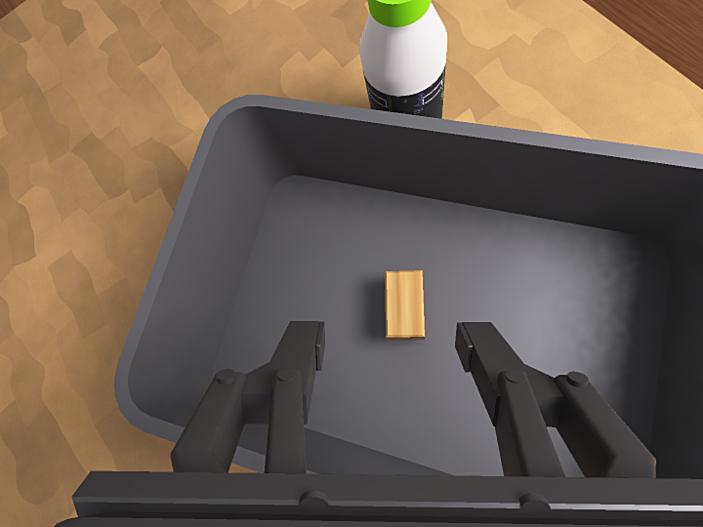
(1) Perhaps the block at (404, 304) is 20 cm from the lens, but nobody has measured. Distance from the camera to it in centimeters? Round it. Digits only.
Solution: 25
